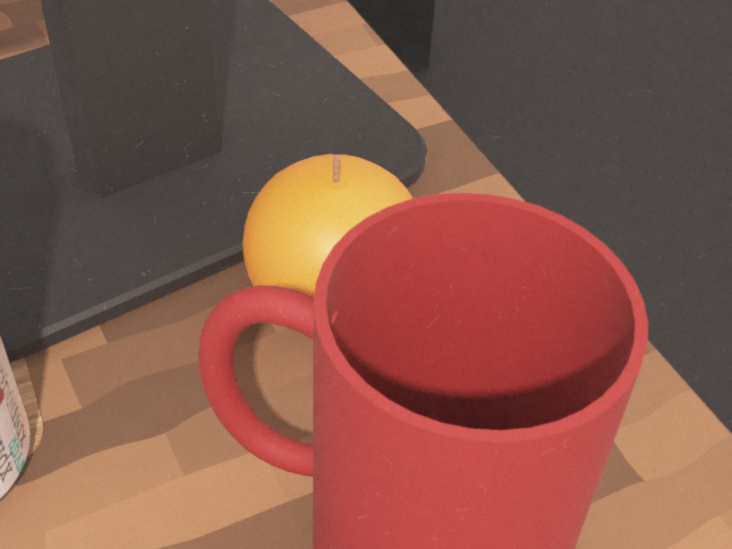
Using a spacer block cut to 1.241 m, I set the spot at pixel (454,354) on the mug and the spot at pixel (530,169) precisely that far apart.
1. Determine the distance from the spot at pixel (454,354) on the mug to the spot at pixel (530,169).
It comes to 1.241 m.
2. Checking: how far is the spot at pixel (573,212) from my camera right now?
1.395 m.
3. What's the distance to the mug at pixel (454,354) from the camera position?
0.243 m.
